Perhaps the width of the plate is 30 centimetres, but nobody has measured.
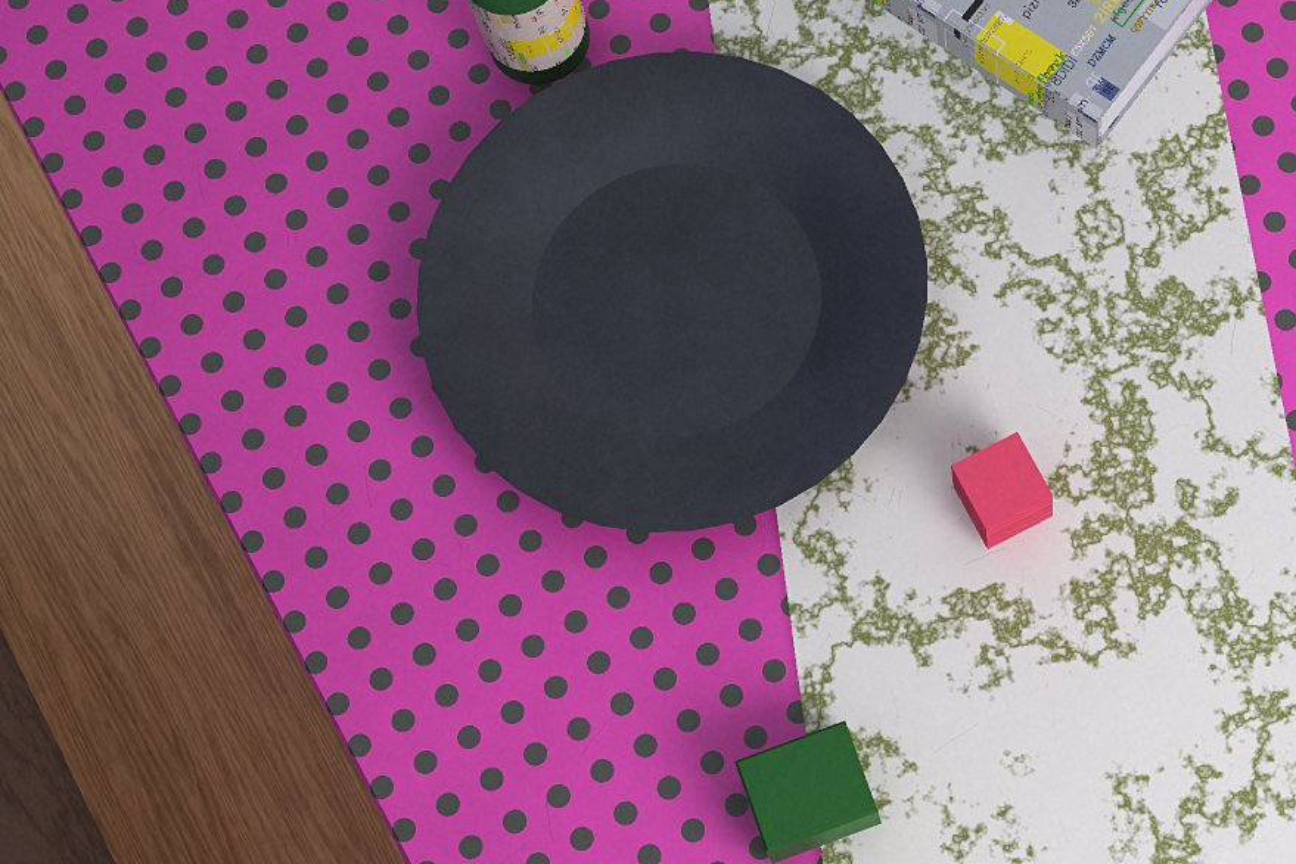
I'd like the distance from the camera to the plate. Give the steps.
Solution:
Real size ≈ 22.4 cm
Edge pixels: (417, 291), (926, 291)
Size in pixels = 926 - 417 = 509 px
Focal length ≈ 2920 px
Distance from the camera = focal length * real size / size in pixels = 2920 * 22.4 / 509 = 128.5 cm
